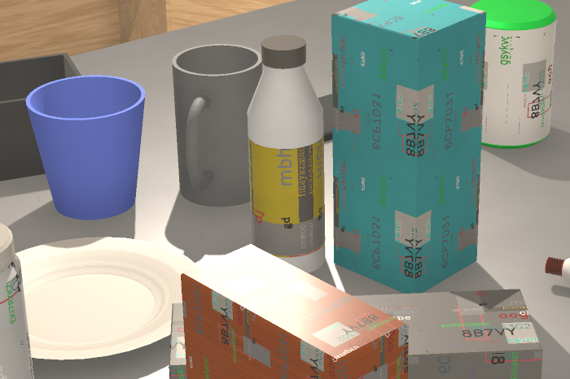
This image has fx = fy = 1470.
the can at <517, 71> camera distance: 1183 mm
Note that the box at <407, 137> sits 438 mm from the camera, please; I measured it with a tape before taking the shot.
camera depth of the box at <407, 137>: 438 mm
